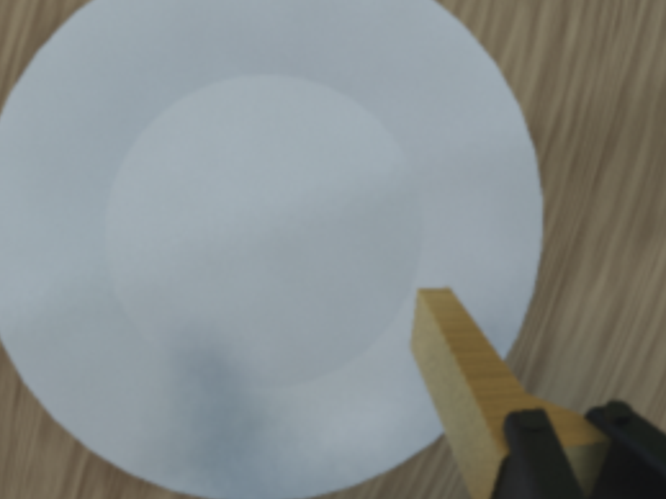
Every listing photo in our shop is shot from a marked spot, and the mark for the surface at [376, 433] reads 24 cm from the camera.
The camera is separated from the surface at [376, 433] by 24 cm.
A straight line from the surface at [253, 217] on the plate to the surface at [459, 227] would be 8 cm long.
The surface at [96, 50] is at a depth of 19 cm.
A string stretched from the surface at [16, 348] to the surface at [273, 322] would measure 9 cm.
